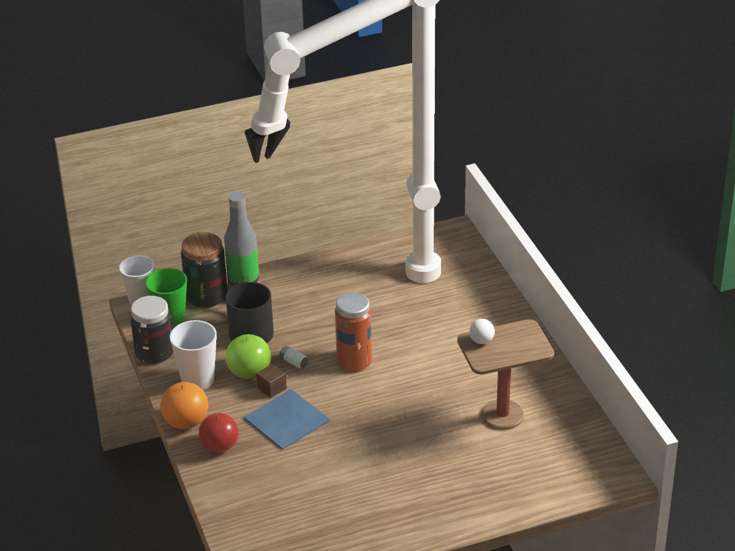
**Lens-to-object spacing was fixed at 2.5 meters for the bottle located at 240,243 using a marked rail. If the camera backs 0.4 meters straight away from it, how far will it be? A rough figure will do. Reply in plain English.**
That would be 2.9 meters.

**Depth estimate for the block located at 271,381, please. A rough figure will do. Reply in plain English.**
That's 2.4 meters.

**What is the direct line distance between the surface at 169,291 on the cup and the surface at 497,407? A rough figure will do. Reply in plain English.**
0.5 meters

